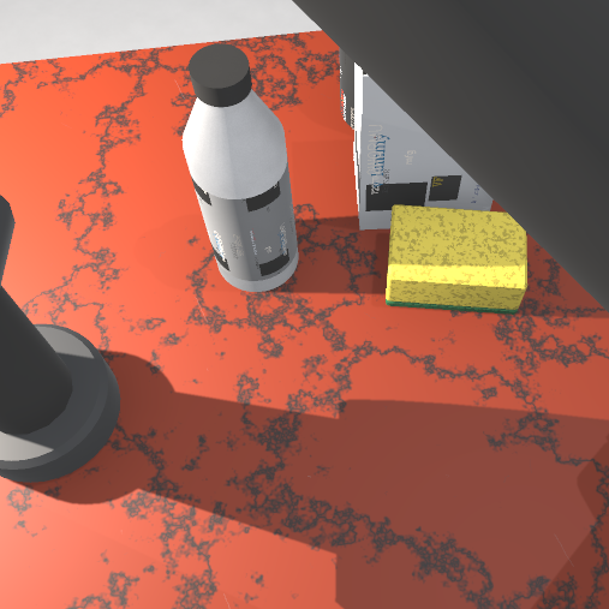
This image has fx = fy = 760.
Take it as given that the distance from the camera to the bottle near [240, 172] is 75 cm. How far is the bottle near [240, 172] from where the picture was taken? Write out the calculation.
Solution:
Depth = 75.0 cm (given)
No estimate is needed, so the answer is 75.0 cm.
